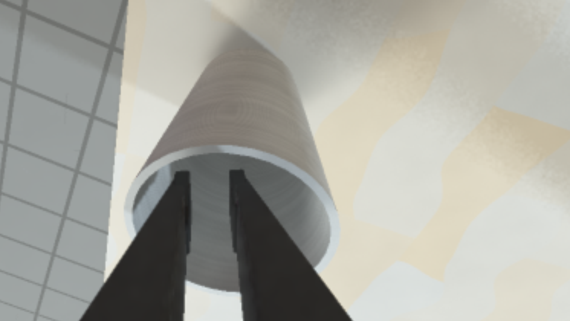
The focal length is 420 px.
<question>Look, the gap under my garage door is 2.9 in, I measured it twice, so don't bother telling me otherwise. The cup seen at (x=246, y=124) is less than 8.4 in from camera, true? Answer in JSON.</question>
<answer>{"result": true}</answer>
